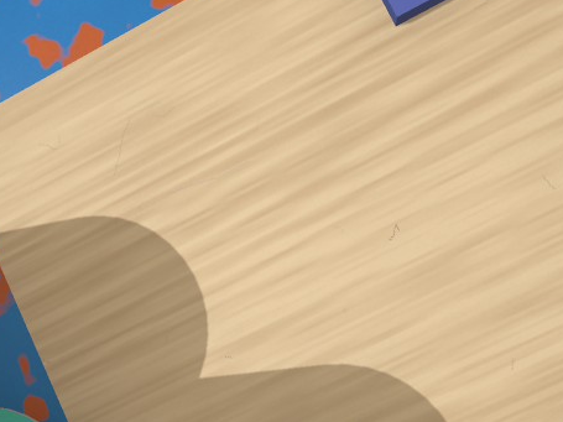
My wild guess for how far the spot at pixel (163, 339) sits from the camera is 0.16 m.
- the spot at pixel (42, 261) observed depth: 0.14 m
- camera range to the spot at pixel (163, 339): 0.13 m
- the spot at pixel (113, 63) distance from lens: 0.14 m
